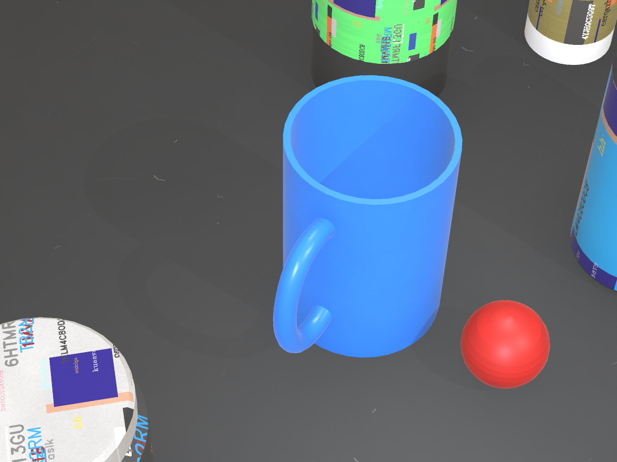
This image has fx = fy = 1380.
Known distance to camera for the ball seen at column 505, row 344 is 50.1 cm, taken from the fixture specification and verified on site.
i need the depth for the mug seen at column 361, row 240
47.9 cm

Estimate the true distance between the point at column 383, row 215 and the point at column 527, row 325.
7.7 cm

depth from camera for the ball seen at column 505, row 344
50.1 cm

